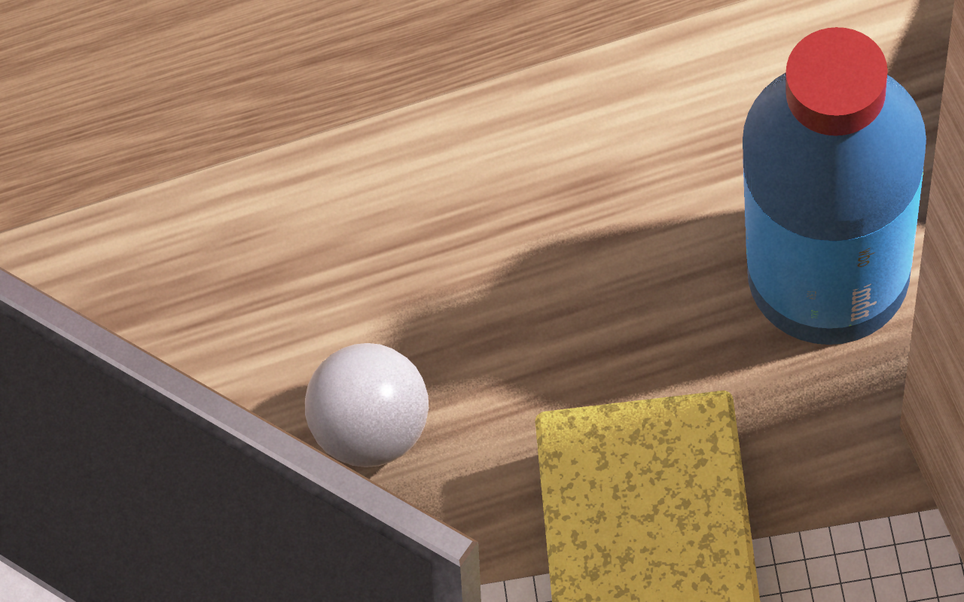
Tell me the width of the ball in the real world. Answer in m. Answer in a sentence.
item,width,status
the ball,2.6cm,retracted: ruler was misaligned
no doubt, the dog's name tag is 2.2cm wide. That'd be about 0.042 m.
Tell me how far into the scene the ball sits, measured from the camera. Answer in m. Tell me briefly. Approximately 0.776 m.
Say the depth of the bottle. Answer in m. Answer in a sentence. The depth is 0.71 m.
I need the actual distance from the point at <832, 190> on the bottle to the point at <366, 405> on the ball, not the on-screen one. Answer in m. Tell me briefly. Around 0.175 m.
